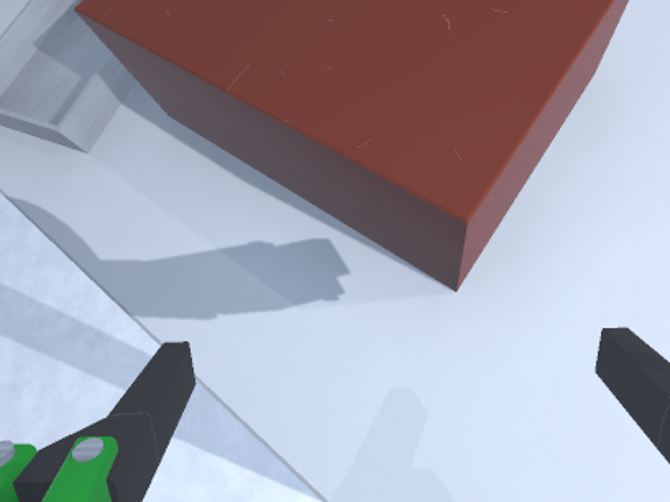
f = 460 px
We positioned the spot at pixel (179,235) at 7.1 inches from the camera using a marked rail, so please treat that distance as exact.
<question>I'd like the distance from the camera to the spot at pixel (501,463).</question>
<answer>5.3 inches</answer>
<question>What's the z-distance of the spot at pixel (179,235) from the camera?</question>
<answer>7.1 inches</answer>
